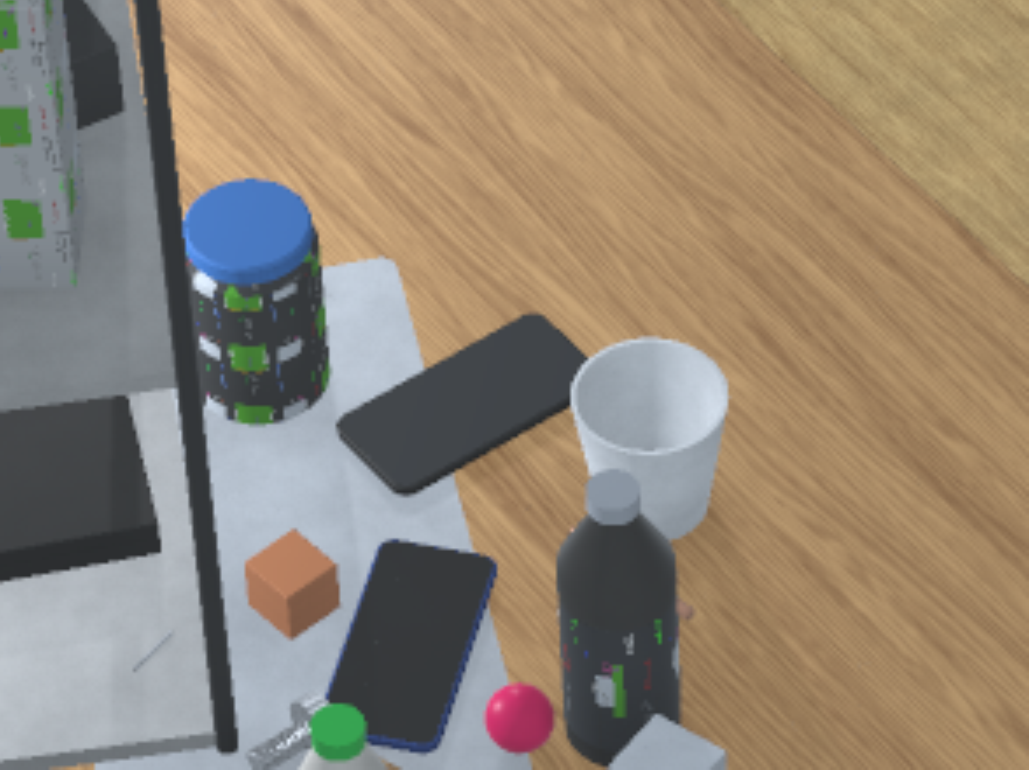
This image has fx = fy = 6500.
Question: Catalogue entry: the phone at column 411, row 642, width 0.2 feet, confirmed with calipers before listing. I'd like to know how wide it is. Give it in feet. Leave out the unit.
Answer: 0.2

